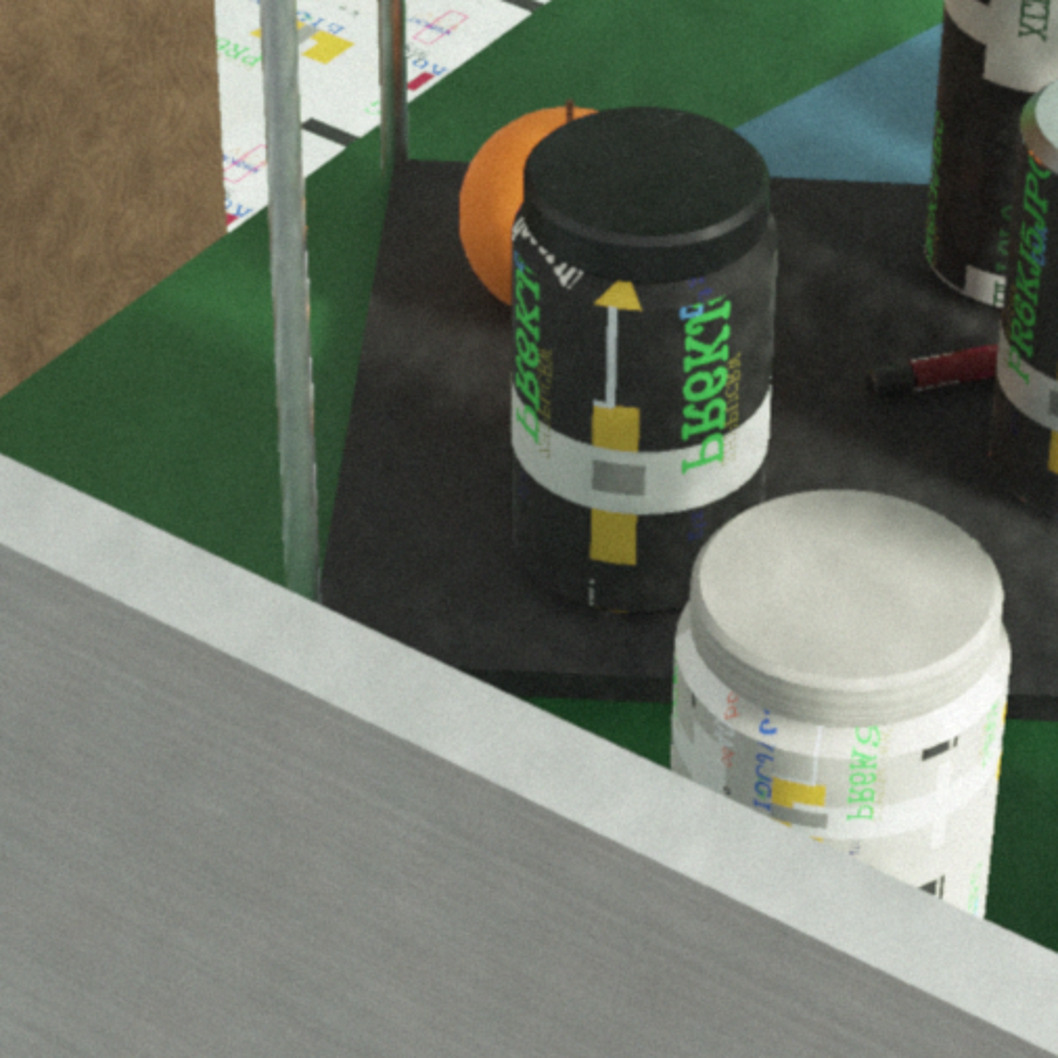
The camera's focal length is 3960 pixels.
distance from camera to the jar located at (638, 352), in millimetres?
Close to 1045 mm.

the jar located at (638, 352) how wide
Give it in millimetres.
It measures about 69 mm.

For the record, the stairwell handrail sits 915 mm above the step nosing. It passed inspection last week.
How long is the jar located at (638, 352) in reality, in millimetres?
Maybe 140 mm.

